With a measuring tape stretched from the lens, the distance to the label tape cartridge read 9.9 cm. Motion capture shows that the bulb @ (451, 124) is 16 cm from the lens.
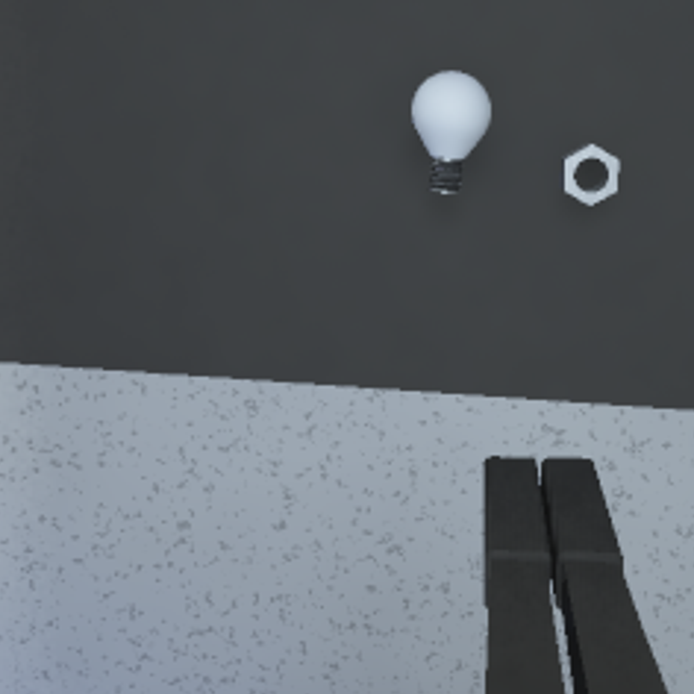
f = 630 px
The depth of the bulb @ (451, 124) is 16 cm.
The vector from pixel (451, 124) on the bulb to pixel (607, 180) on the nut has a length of 5.1 cm.
